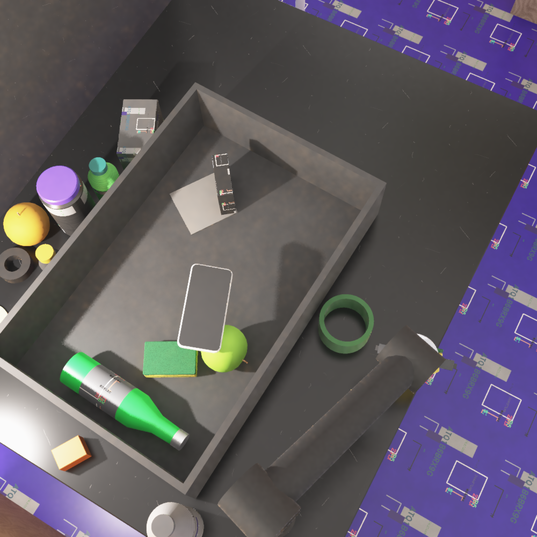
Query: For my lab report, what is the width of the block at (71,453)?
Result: 5.2 centimeters
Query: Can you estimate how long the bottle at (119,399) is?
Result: 23.6 centimeters
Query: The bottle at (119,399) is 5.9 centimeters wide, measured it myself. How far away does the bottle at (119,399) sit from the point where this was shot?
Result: 108.4 centimeters
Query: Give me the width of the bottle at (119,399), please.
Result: 5.9 centimeters
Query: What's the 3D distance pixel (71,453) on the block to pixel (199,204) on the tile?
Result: 49.7 centimeters
